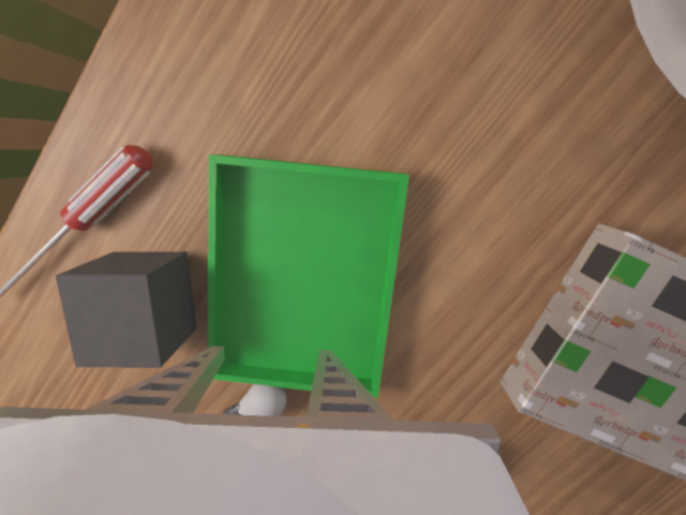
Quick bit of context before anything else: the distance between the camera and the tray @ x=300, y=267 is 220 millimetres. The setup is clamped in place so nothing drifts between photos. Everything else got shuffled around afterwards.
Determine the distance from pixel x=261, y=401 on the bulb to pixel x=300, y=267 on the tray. Approximately 79 millimetres
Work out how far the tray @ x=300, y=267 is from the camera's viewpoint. 220 millimetres
